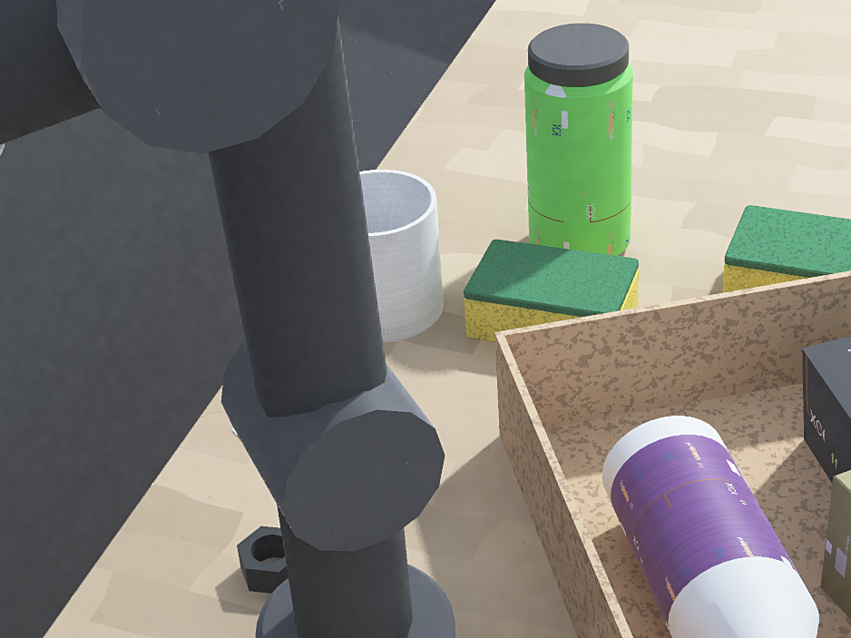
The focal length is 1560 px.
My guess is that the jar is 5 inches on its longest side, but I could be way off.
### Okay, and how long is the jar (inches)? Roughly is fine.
Approx. 6 inches

